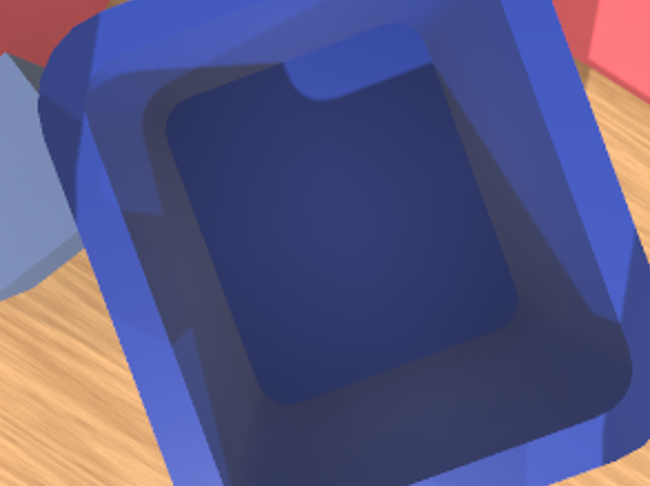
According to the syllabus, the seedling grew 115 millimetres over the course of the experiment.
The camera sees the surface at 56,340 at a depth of 234 millimetres.
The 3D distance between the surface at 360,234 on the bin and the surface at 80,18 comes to 95 millimetres.
